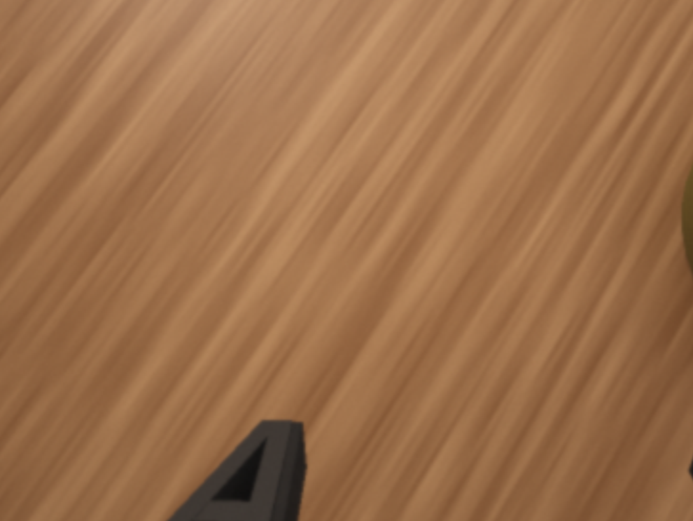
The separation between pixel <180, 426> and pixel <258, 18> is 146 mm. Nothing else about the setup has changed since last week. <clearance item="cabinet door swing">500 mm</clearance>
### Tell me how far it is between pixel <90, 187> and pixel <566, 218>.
Approximately 166 mm.

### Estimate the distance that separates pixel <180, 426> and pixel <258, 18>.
146 mm.

